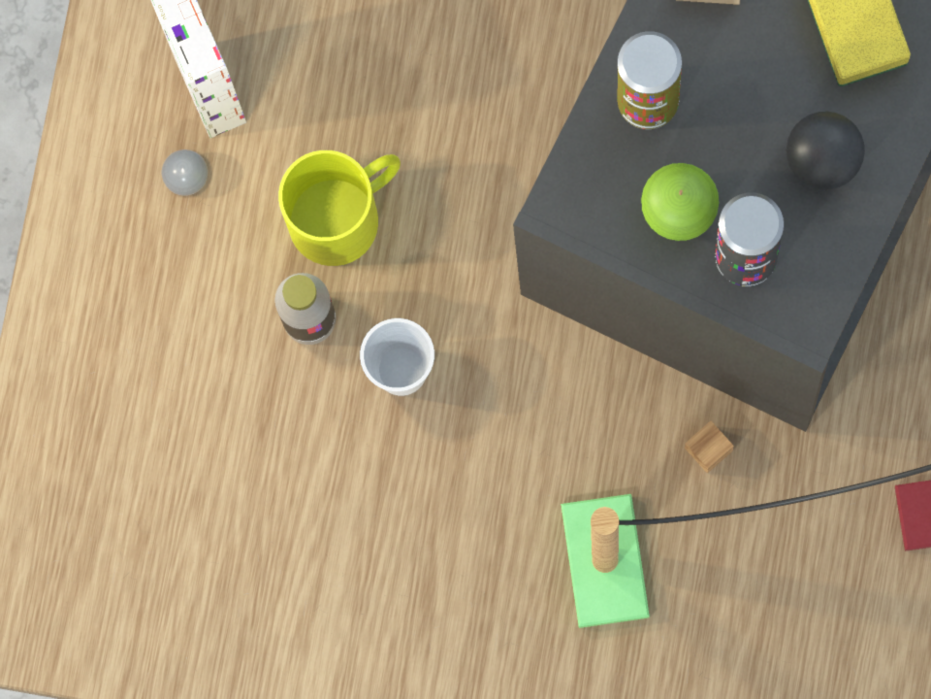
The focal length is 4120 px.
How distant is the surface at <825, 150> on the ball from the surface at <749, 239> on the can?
0.13 m.
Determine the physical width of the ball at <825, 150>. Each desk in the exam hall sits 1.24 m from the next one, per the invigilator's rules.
0.07 m.
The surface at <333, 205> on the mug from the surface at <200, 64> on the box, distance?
0.24 m.
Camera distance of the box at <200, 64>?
3.65 m.
